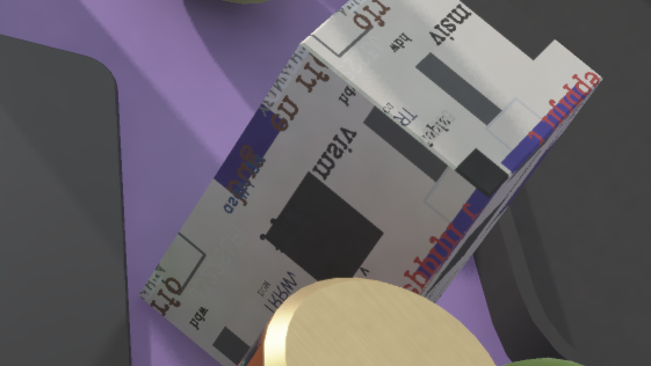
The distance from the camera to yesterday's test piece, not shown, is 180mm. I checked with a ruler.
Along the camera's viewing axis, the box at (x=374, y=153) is 904mm out.
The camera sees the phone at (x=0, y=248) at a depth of 955mm.
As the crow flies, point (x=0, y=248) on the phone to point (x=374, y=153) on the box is 124mm.
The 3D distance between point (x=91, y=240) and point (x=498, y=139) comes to 139mm.
